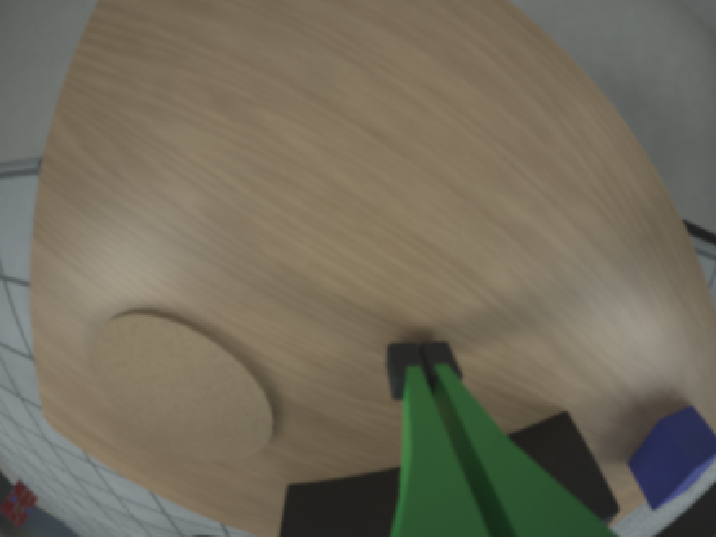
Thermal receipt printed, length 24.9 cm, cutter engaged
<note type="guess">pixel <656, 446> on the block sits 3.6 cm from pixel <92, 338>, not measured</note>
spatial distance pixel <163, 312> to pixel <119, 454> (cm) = 14.1
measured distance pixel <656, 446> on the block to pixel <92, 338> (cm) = 35.3
